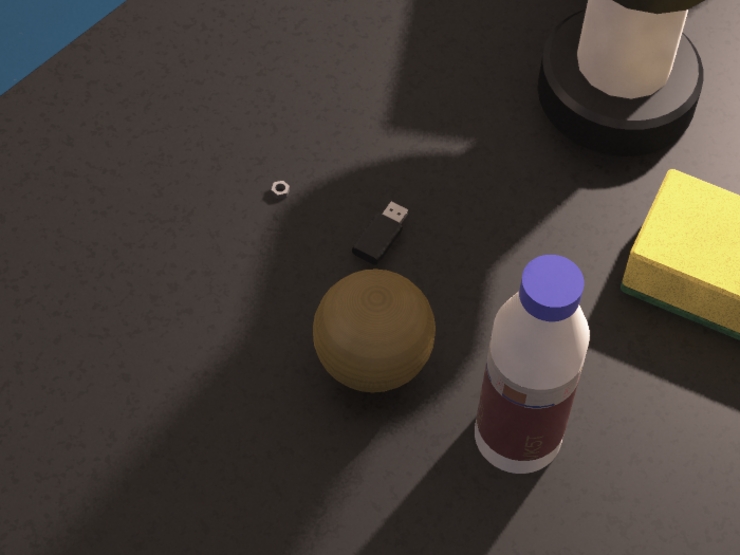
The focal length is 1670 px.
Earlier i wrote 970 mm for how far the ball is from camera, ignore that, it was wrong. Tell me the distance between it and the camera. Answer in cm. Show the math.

True size: about 6.5 cm
Opposite edges: (313, 330), (435, 330)
Size in pixels = 435 - 313 = 122 px
Depth = focal length * true size / size in pixels = 1670 * 6.5 / 122 = 89.0 cm
